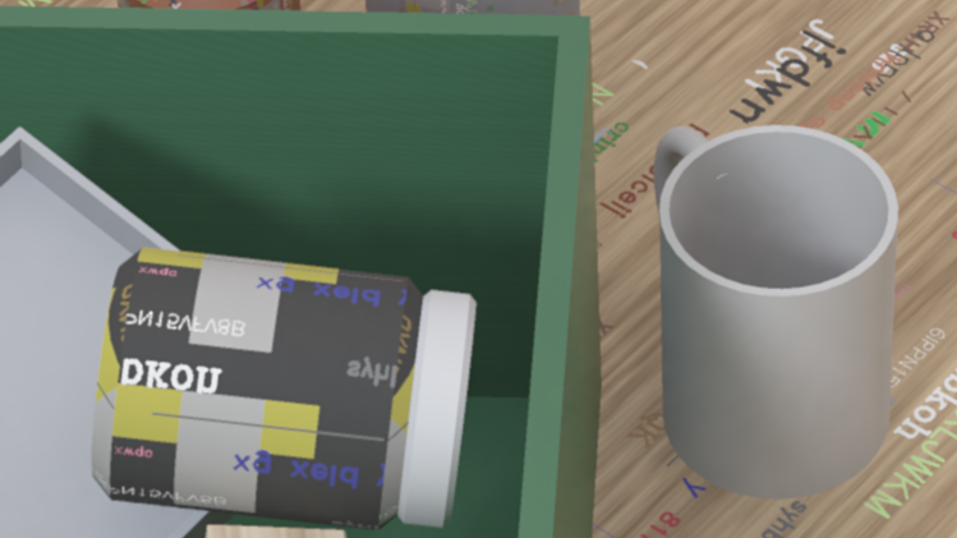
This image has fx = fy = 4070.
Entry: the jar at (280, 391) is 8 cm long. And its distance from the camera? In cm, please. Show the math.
True size ≈ 8.0 cm, as given
Edges: (98, 370), (463, 412)
Size in pixels = √((463 - 98)² + (412 - 370)²) = 367 px
Depth = focal length · true size / size in pixels = 4070 · 8.0 / 367 = 88.7 cm
